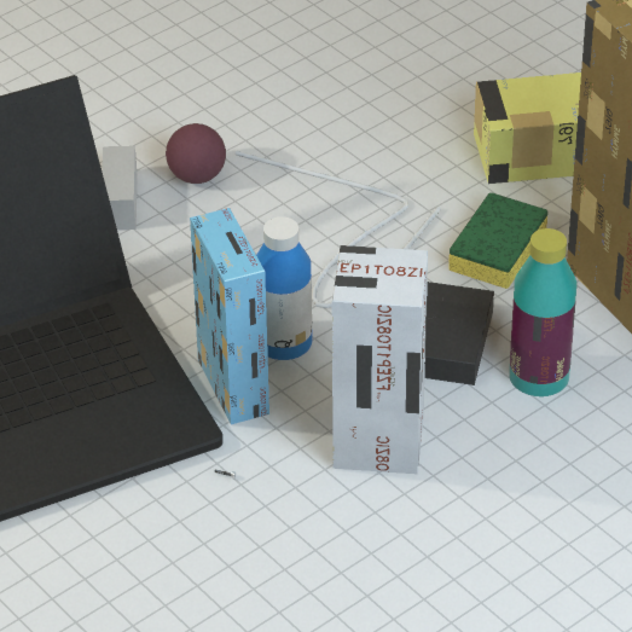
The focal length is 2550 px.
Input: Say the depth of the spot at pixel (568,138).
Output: 2.38m.
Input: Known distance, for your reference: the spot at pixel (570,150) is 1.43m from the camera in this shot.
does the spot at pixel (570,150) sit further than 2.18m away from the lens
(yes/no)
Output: No.
